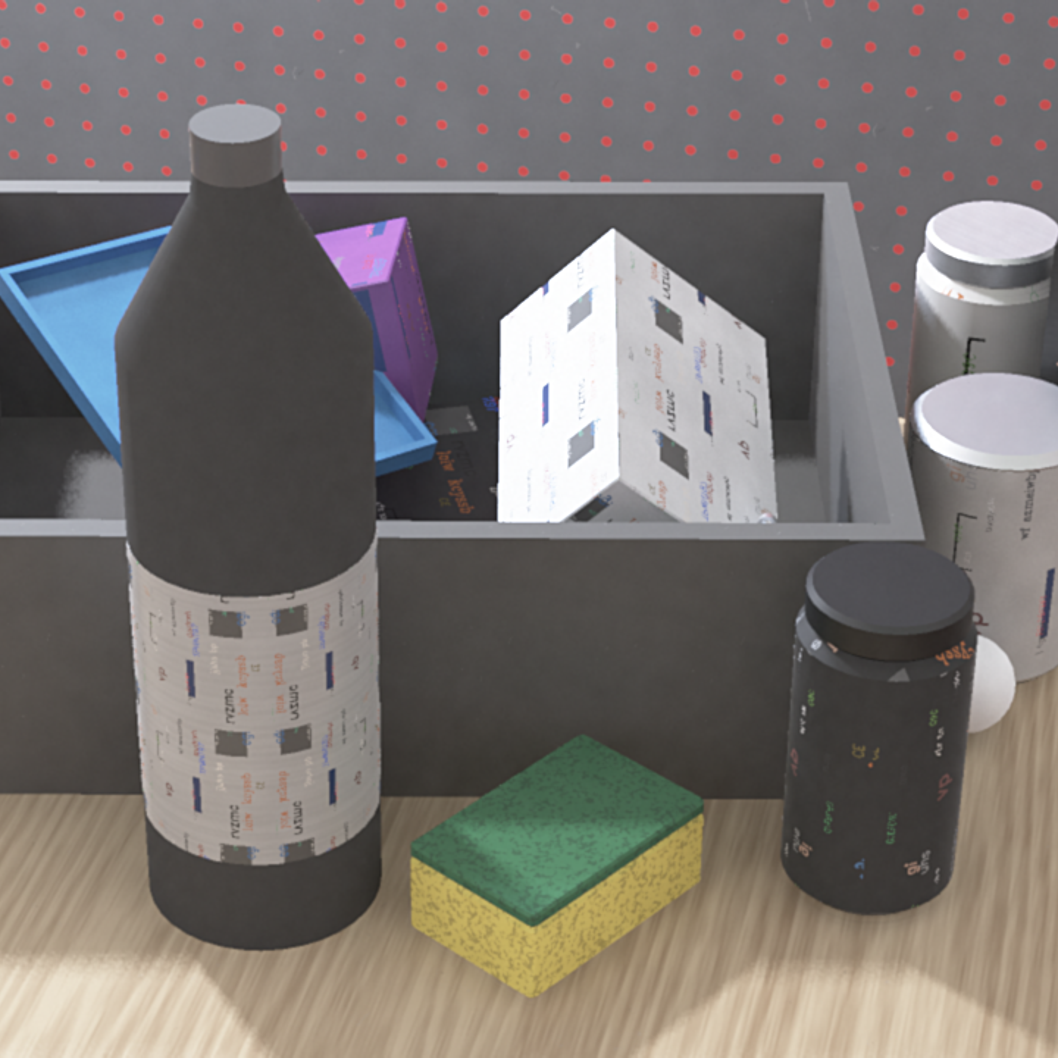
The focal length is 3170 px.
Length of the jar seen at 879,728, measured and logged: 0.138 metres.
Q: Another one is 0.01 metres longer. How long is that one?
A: That comes to 0.148 metres.
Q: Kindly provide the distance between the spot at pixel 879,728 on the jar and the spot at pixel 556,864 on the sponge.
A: I get 0.125 metres.
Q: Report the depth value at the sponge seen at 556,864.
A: 1.139 metres.
